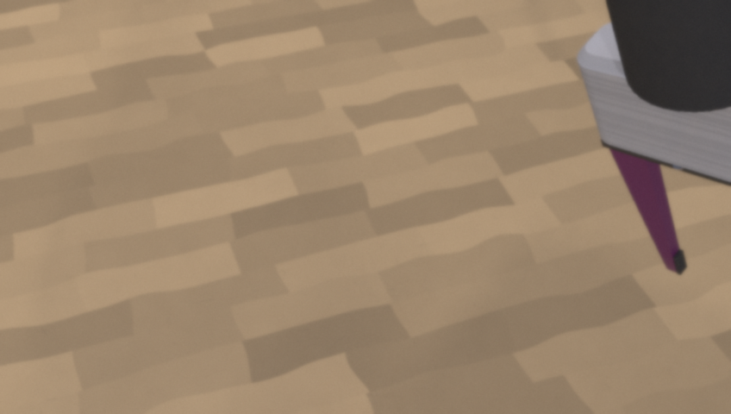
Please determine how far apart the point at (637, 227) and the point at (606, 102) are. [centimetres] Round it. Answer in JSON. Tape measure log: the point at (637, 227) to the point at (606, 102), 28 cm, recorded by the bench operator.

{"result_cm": 28}

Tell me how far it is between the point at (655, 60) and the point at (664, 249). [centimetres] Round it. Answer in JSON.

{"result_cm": 16}

